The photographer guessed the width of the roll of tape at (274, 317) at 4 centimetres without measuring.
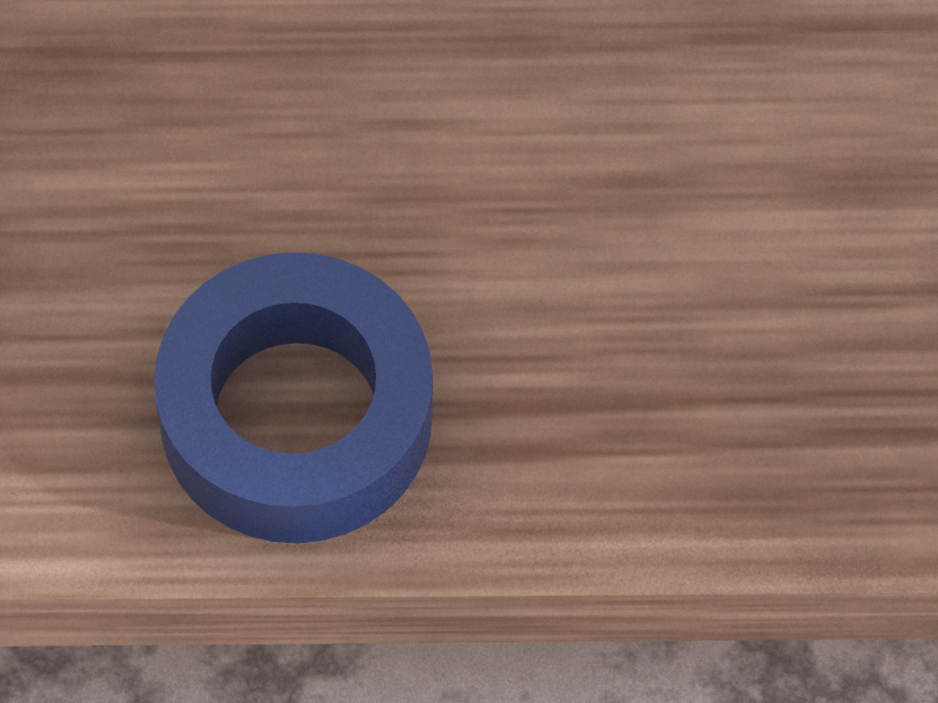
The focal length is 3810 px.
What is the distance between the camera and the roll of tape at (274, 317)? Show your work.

True size ≈ 5.3 cm
Edge pixels: (158, 411), (432, 384)
Size in pixels = √((432 − 158)² + (411 − 384)²) = 275 px
Distance = focal length × true size ÷ size in pixels = 3810 × 5.3 ÷ 275 = 73.4 cm
